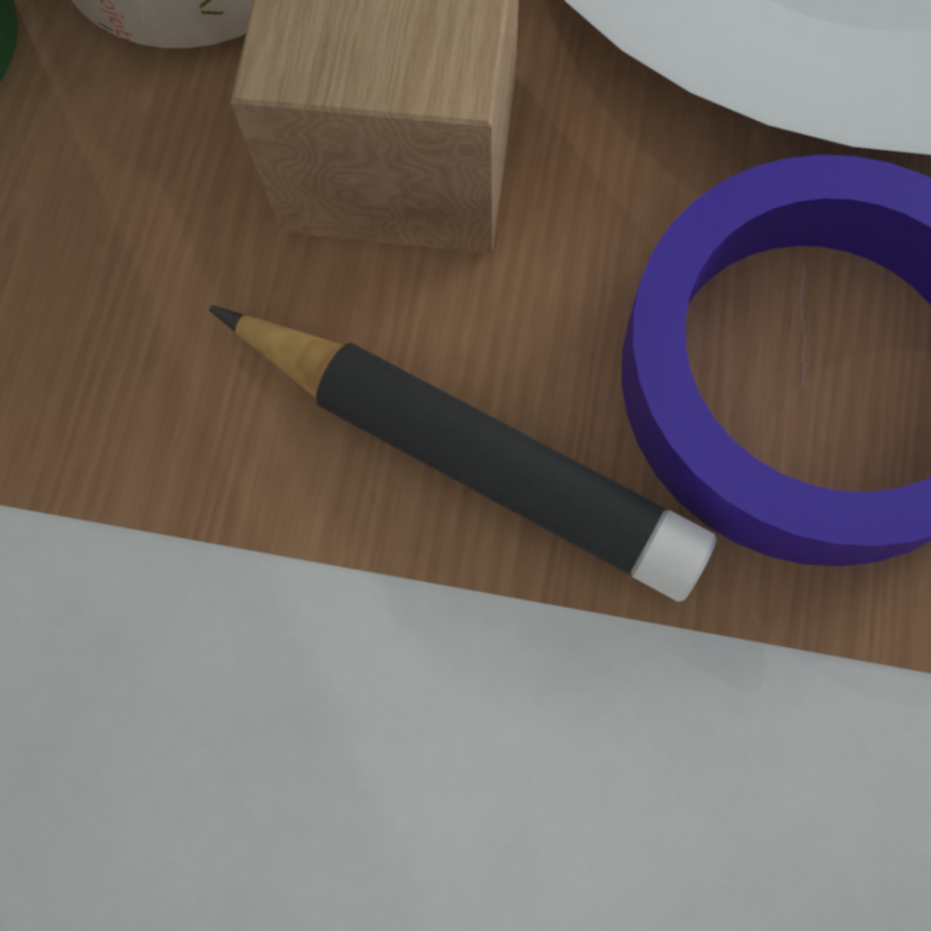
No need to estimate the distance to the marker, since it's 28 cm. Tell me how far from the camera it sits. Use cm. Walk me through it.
Depth ~ 28.0 cm (from the question)
No estimate is needed, so the answer is 28.0 cm.
